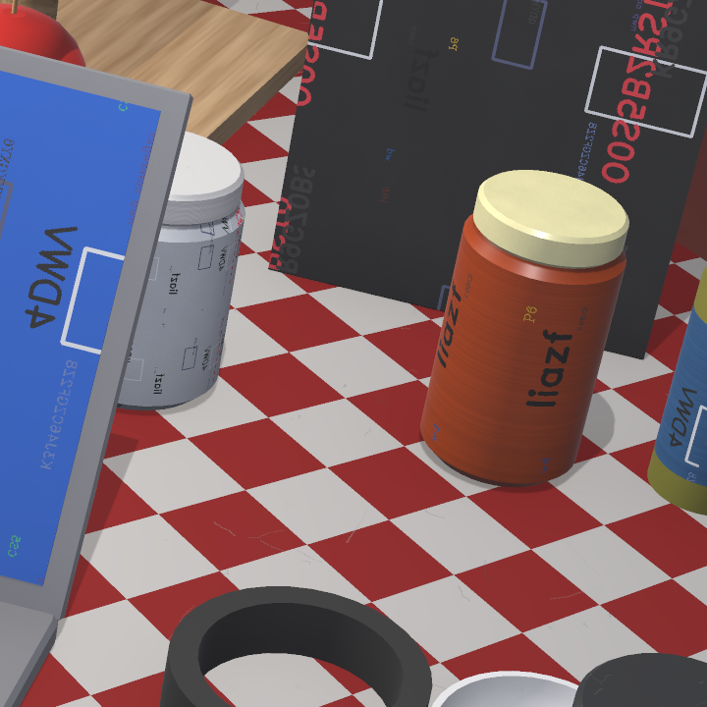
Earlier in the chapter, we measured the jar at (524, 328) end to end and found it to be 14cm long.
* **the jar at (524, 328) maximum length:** 14cm
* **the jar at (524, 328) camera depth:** 99.2cm
